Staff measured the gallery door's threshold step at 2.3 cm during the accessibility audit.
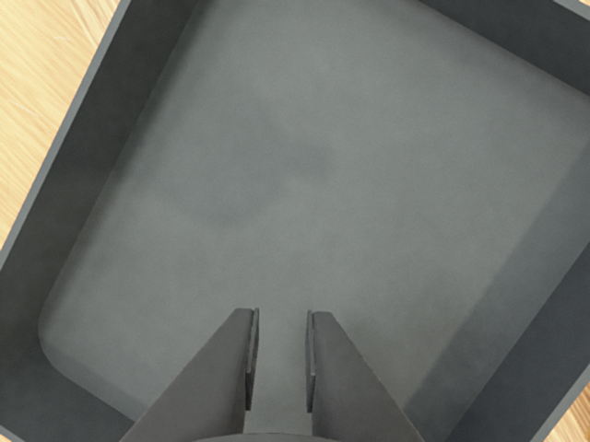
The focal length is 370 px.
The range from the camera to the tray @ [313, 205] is 17.2 cm.
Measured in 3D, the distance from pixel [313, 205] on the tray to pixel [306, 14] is 8.5 cm.
